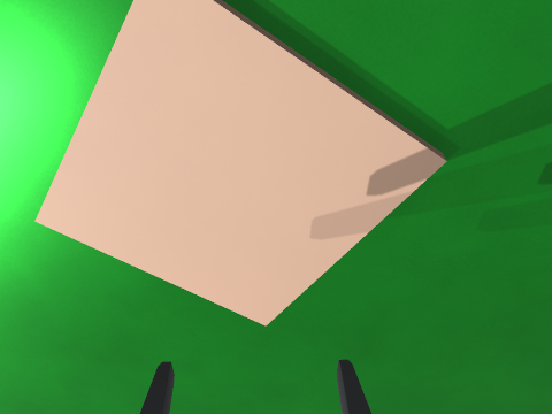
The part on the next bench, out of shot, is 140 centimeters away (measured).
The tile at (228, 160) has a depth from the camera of 14.3 centimeters.
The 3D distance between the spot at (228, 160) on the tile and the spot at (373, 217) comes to 5.4 centimeters.
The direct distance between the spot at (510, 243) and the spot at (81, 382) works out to 21.7 centimeters.
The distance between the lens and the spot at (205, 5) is 11.5 centimeters.
